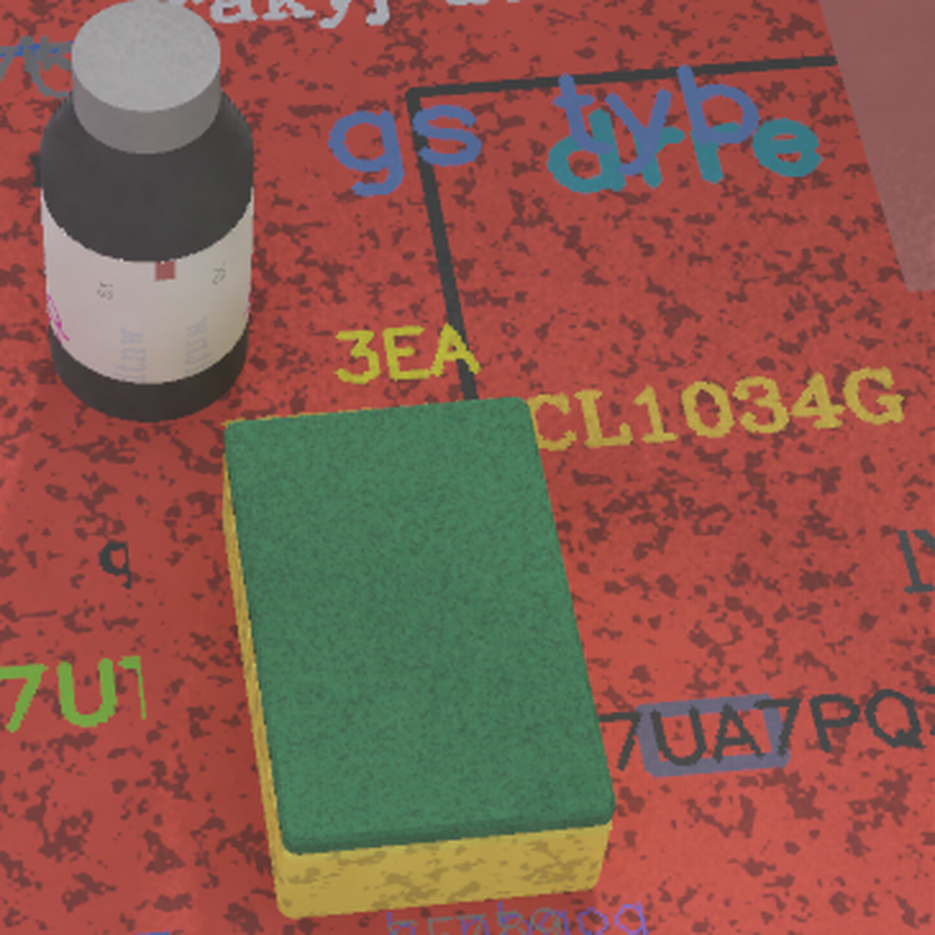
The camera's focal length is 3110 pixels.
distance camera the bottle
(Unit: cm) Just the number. 63.3
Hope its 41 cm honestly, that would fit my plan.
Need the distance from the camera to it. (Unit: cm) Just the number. 63.3
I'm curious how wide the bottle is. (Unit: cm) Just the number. 4.4
